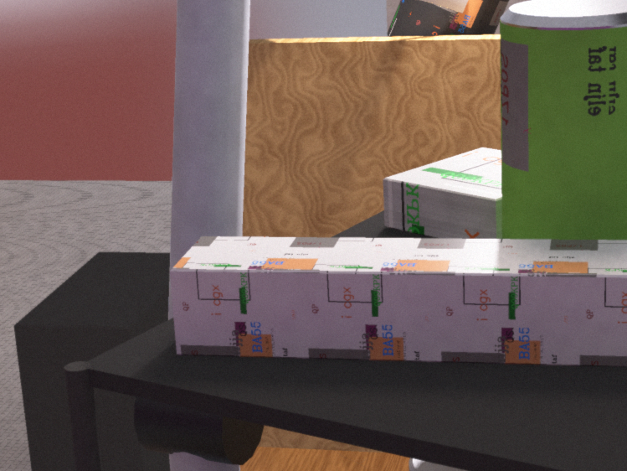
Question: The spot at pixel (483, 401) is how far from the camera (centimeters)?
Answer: approximately 53 cm

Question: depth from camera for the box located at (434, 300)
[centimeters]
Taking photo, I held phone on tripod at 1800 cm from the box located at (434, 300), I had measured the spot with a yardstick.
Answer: 1800 cm can't be right. It looks like about 56 cm.

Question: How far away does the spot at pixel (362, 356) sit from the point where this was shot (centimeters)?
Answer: approximately 57 cm

